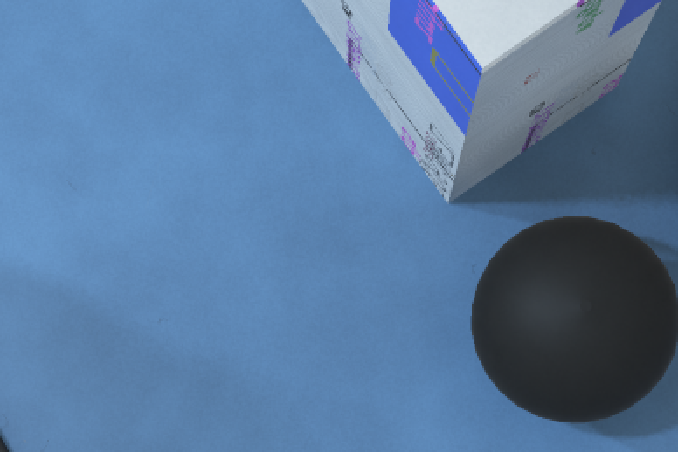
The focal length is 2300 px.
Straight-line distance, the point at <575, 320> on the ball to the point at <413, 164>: 8.7 cm.
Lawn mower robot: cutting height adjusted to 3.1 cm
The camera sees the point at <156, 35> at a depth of 67.5 cm.
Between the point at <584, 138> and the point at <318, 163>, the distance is 7.7 cm.
